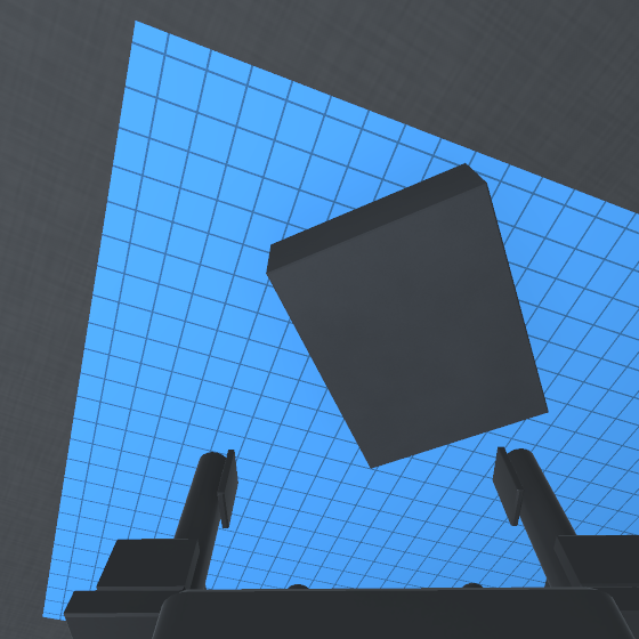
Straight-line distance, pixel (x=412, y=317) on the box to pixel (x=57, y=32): 18.7 cm.
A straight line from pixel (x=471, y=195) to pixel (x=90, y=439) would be 25.7 cm long.
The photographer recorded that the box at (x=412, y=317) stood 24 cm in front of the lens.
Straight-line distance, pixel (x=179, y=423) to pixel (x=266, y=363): 7.1 cm.
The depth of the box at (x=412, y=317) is 24 cm.
